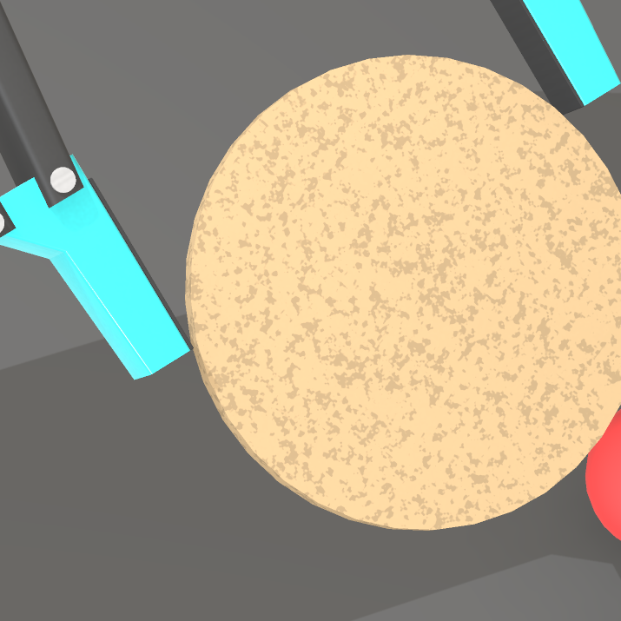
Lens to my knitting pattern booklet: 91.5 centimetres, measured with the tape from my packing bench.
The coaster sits 72.6 centimetres from the camera.
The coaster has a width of 8.7 centimetres.
